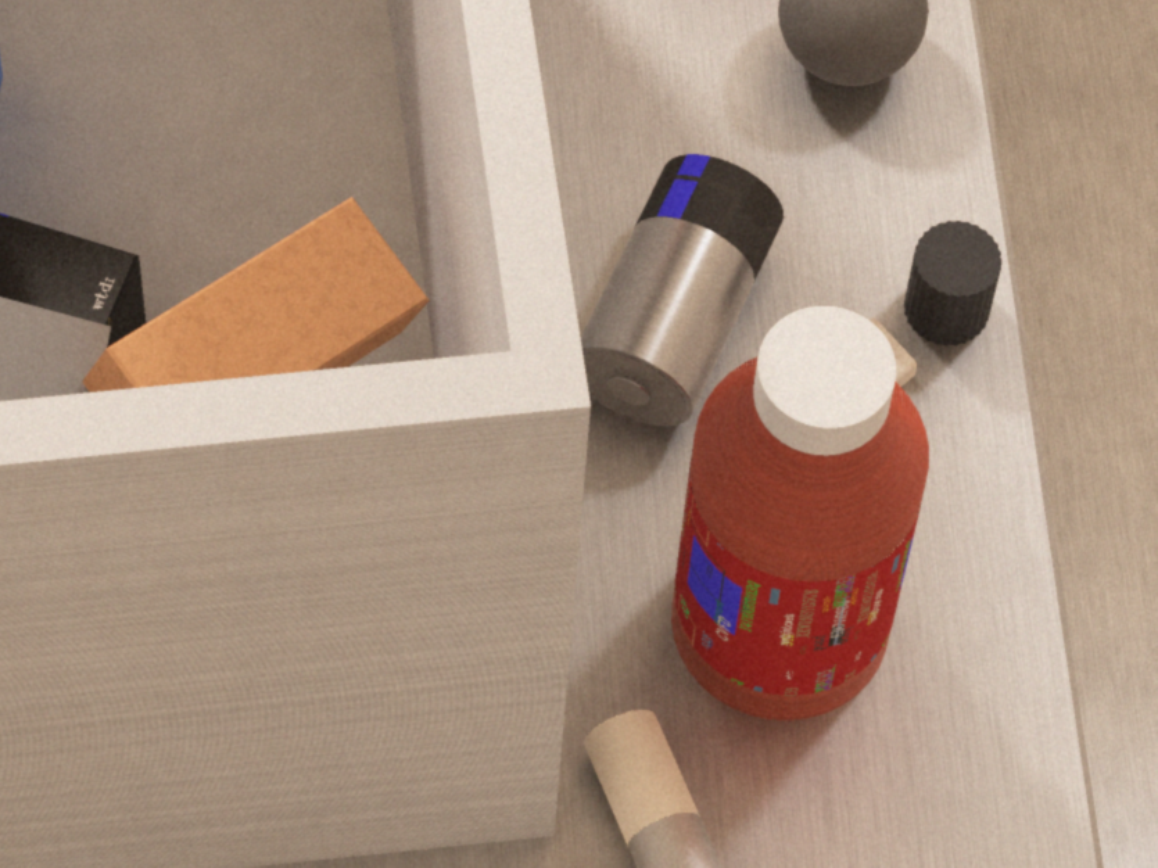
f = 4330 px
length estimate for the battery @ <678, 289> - 7 centimetres
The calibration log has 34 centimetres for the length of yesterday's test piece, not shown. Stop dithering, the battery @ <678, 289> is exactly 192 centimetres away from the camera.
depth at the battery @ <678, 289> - 192 centimetres
